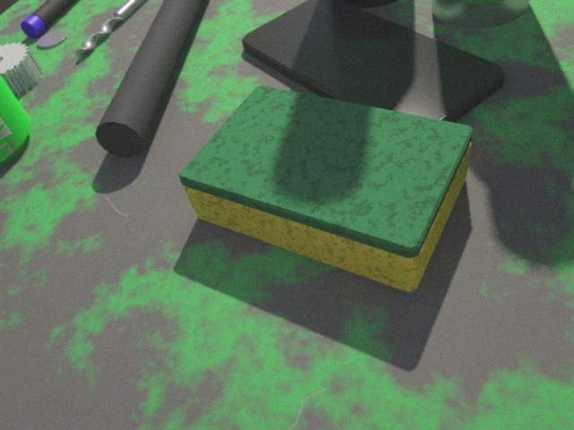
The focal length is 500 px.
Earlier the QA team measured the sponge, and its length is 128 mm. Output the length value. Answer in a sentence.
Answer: The overall length of the sponge works out to 128 mm.
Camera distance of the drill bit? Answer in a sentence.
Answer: The range from the camera to the drill bit is 442 mm.
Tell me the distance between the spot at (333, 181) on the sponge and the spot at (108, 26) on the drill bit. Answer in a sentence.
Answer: As the crow flies, the spot at (333, 181) on the sponge to the spot at (108, 26) on the drill bit is 315 mm.
